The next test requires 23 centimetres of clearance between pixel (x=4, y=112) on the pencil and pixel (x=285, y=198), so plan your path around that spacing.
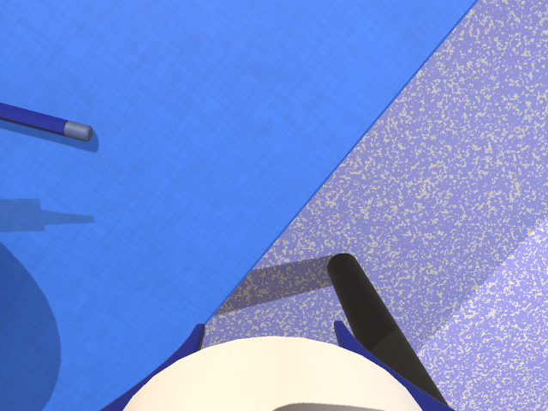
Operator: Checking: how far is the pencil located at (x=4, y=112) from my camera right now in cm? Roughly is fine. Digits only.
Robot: 25
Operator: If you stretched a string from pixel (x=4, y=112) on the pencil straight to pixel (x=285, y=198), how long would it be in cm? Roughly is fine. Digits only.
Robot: 17
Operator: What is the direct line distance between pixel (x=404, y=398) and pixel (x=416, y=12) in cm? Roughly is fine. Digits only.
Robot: 24
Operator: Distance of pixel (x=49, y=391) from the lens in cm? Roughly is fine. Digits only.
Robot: 30
